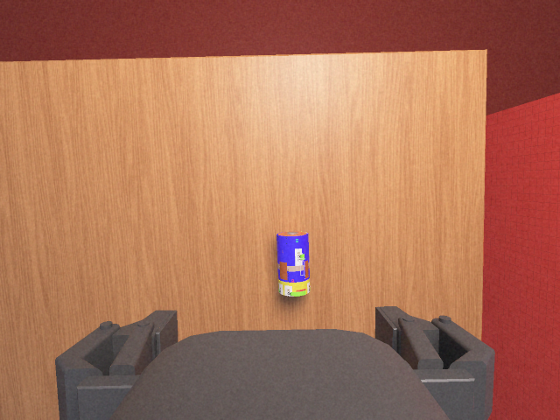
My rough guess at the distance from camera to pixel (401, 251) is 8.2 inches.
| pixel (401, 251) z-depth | 13.7 inches |
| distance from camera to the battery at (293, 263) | 12.2 inches |
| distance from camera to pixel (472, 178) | 13.5 inches |
